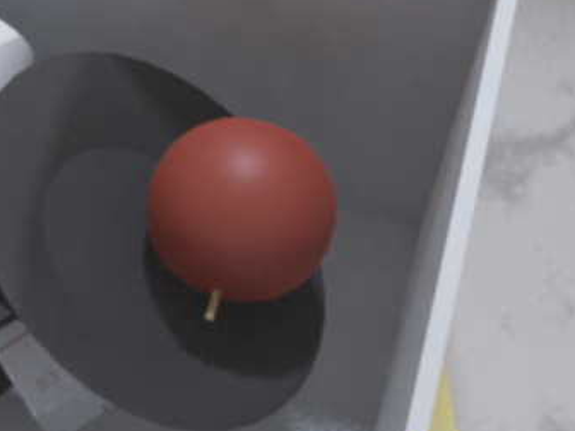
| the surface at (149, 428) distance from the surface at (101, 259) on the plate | 15.5 cm |
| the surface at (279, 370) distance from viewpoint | 36.1 cm |
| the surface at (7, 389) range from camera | 48.3 cm |
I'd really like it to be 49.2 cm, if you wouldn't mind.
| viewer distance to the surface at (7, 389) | 48.3 cm |
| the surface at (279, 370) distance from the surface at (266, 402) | 1.8 cm |
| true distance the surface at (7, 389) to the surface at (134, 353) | 17.4 cm |
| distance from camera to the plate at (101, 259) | 34.6 cm |
